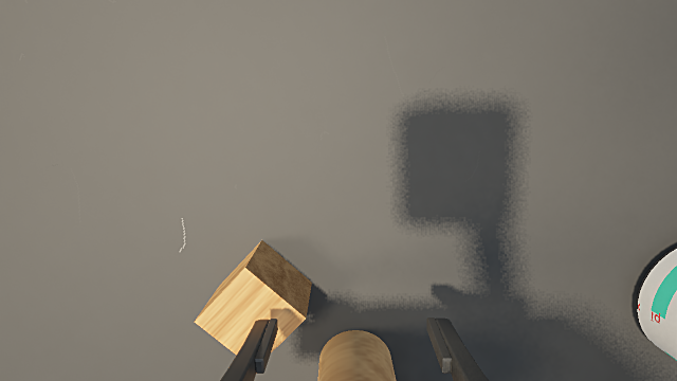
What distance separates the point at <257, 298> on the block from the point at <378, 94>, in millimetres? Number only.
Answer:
86
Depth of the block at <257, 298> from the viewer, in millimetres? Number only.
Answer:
125
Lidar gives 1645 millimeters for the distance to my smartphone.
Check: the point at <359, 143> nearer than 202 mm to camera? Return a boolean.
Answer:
True
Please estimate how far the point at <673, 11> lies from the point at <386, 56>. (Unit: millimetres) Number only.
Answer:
105
